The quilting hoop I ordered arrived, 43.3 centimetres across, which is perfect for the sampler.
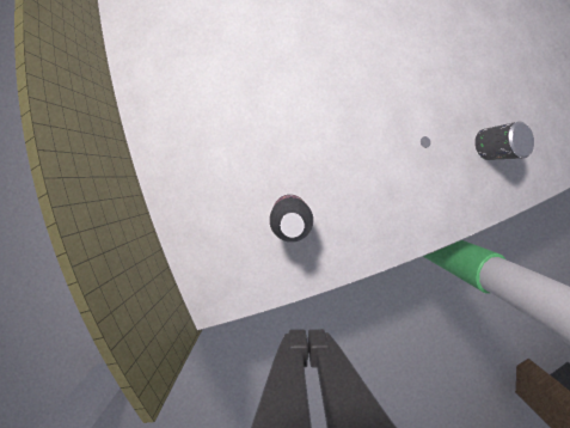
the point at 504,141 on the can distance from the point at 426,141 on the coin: 15.4 centimetres
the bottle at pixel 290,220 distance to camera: 39.8 centimetres
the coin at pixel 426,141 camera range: 55 centimetres
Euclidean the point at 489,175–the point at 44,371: 273.8 centimetres
